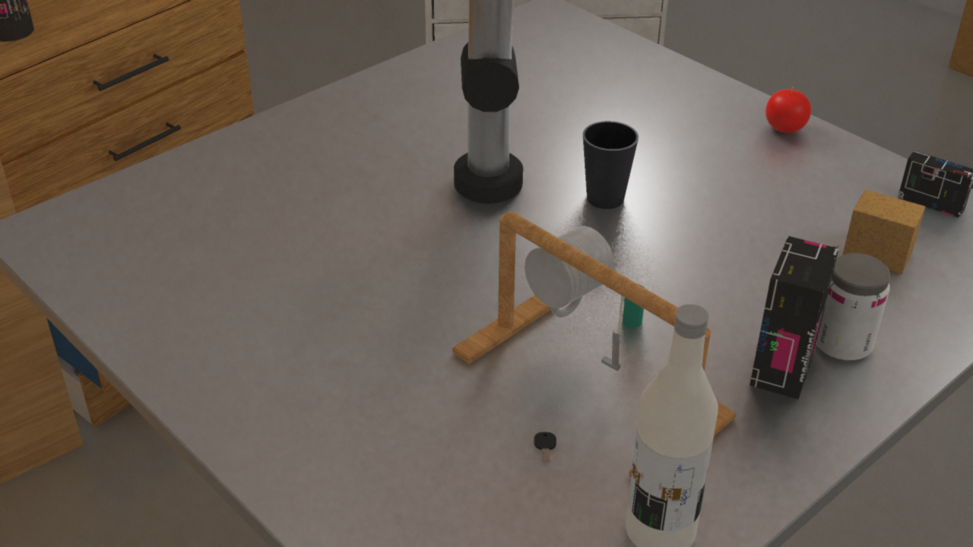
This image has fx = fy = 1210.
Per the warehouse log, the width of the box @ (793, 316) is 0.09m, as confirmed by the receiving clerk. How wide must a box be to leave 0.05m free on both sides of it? It works out to 0.19m.
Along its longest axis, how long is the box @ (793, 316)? 0.26m.
